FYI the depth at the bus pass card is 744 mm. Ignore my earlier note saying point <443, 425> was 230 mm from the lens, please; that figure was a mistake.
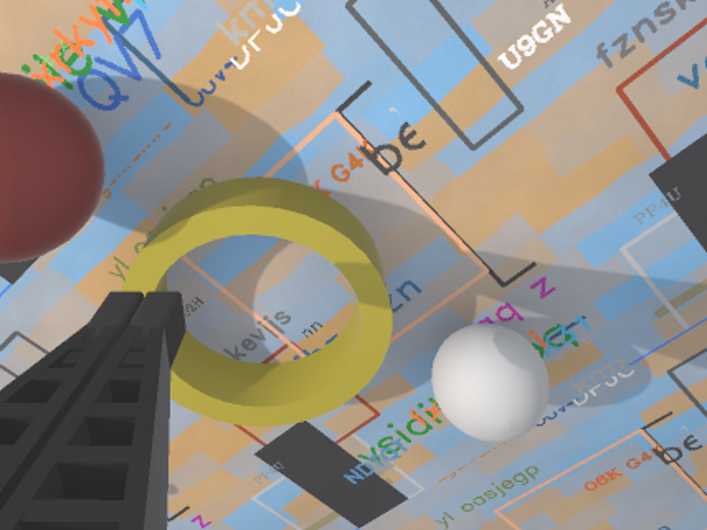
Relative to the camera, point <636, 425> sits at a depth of 265 mm.
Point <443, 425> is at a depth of 259 mm.
